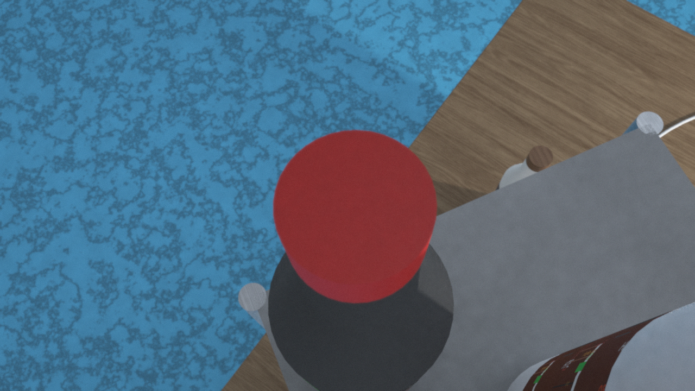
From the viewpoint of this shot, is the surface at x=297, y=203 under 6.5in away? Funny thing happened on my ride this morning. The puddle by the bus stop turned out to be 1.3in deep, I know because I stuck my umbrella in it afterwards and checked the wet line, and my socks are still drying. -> Yes
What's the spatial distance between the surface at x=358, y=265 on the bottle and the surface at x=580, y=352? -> I'd say 6.1in.
